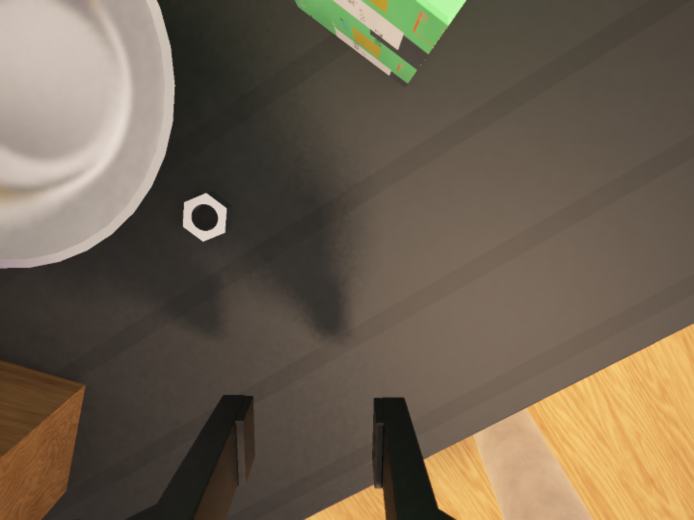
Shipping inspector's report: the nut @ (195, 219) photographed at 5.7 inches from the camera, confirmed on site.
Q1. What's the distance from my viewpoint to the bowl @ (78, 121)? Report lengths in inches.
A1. about 5.5 inches

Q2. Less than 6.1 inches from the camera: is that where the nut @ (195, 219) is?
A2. yes

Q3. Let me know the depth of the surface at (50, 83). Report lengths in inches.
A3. about 5.4 inches

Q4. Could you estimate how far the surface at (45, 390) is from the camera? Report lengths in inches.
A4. about 6.1 inches

